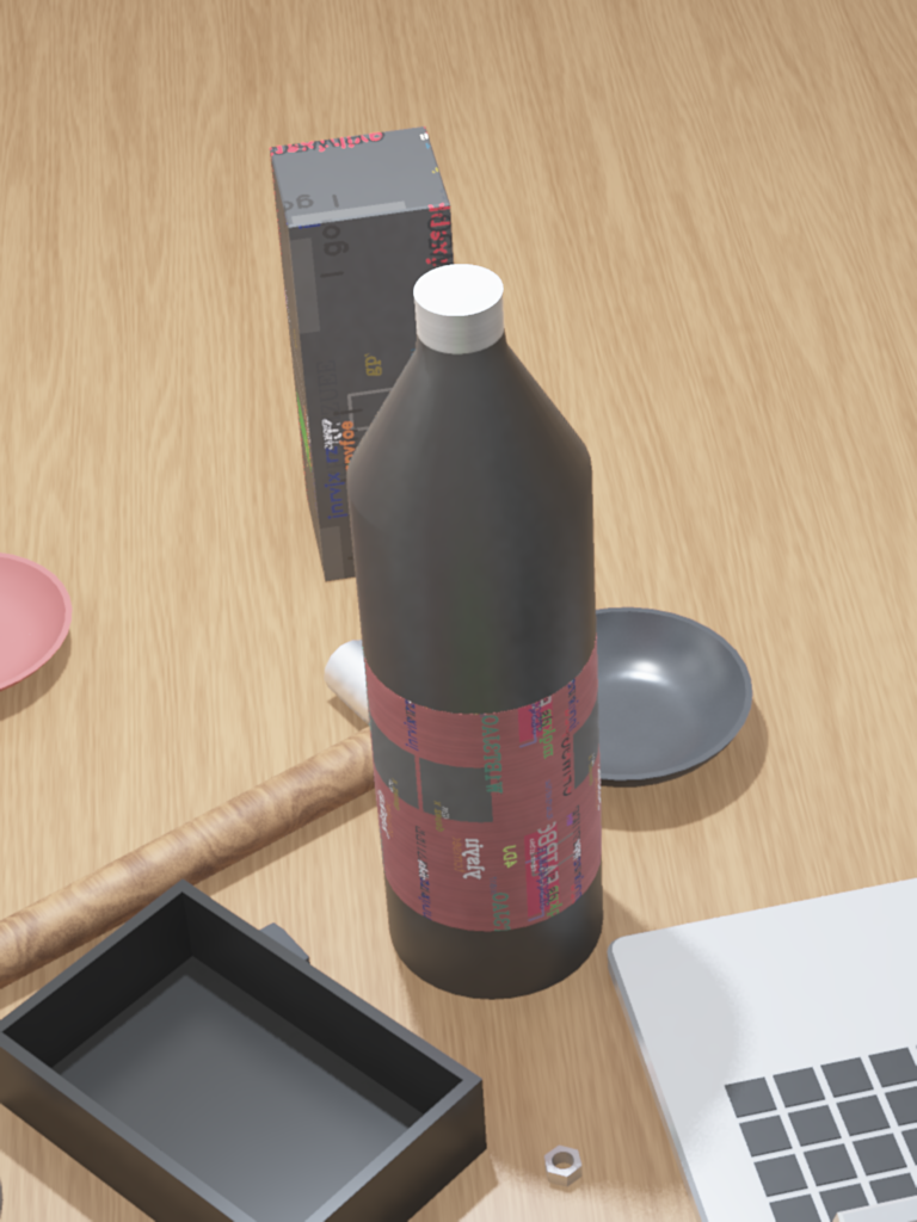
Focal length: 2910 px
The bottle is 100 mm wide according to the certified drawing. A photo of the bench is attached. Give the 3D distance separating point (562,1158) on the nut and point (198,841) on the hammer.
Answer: 248 mm.
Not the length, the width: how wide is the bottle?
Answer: 100 mm.
